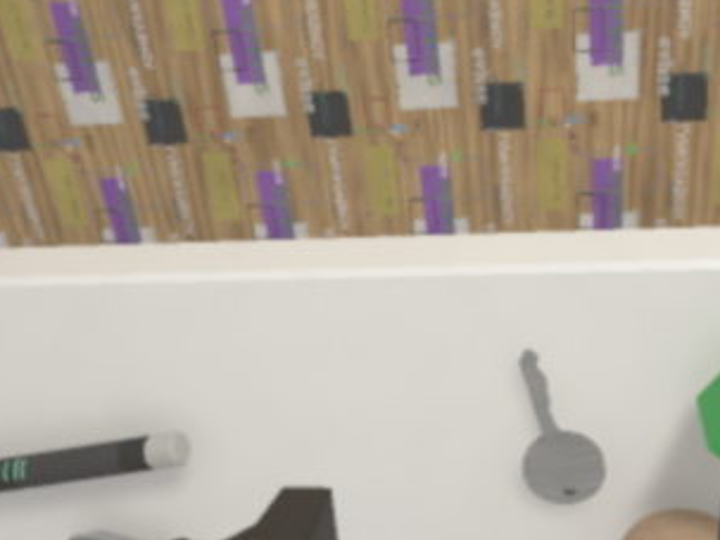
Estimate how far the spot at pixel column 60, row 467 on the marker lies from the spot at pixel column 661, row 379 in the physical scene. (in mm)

Going straight from the spot at pixel column 60, row 467 on the marker to the spot at pixel column 661, row 379 covers 189mm.

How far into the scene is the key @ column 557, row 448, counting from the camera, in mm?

The depth at the key @ column 557, row 448 is 238mm.

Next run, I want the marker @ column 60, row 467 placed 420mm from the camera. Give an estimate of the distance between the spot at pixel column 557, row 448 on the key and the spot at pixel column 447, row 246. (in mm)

The straight-line distance between the spot at pixel column 557, row 448 on the key and the spot at pixel column 447, row 246 is 69mm.

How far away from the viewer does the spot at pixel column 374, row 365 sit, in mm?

The spot at pixel column 374, row 365 has a depth from the camera of 246mm.

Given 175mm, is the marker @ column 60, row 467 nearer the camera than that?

No

